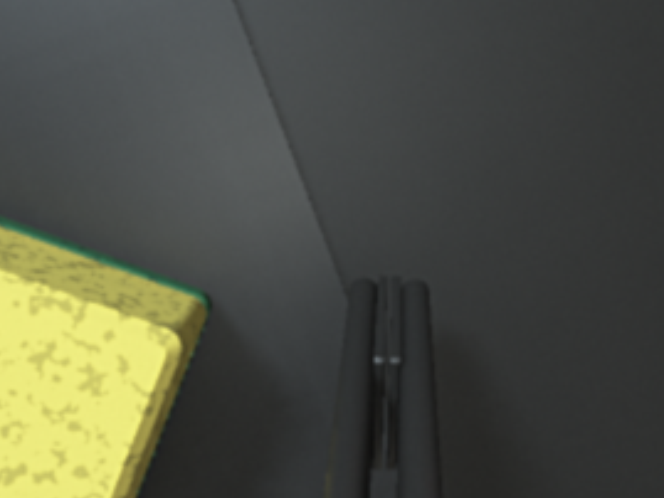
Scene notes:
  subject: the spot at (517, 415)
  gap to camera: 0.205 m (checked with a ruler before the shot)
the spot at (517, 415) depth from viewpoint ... 0.205 m
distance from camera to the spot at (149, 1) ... 0.182 m
